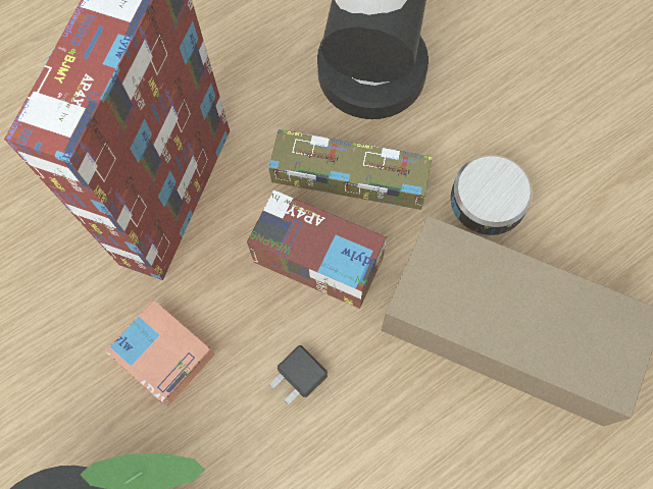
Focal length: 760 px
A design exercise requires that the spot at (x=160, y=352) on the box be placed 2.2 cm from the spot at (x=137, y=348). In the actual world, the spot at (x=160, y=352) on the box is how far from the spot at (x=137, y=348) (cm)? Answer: 2.5
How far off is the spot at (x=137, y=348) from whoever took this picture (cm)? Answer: 76.9
